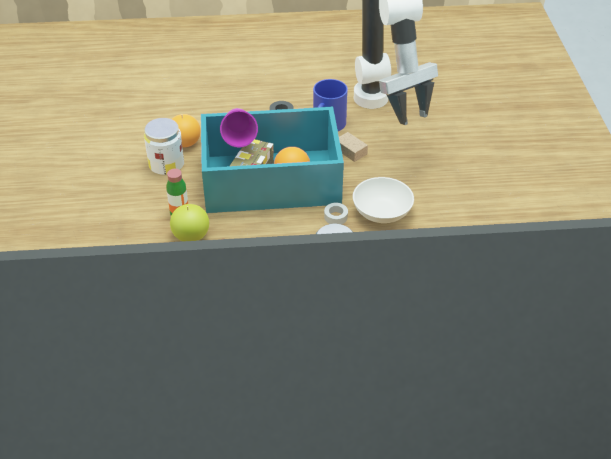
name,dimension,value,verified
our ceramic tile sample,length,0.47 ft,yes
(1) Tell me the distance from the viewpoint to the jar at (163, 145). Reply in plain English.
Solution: Looks like 6.4 ft.
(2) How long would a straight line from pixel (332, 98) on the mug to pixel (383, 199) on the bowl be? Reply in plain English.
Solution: I get 0.9 ft.
